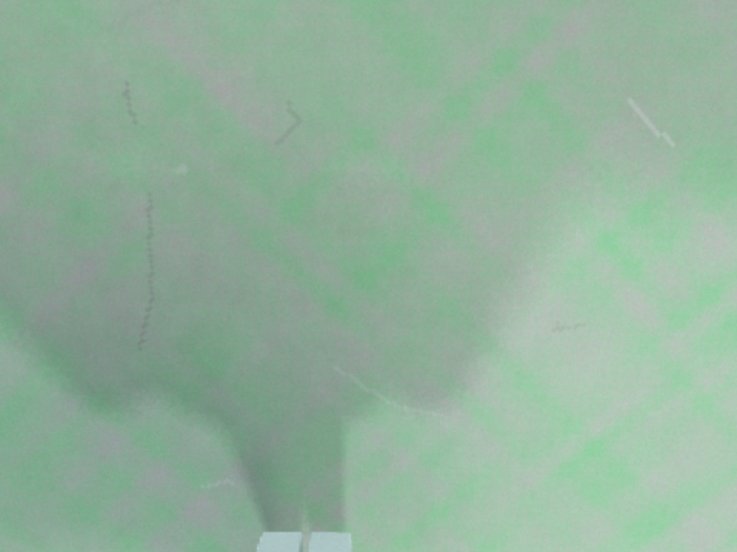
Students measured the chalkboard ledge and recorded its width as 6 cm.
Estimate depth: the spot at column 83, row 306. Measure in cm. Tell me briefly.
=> Looks like 10 cm.
